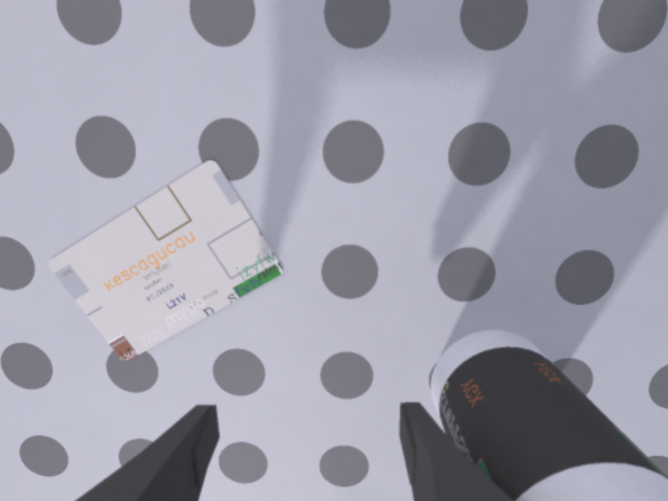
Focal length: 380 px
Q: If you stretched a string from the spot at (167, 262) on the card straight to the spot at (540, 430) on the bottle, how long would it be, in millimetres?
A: The direct distance between the spot at (167, 262) on the card and the spot at (540, 430) on the bottle works out to 145 millimetres.
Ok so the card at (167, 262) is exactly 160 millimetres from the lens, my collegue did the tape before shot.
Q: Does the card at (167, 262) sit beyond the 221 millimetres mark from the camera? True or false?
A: false
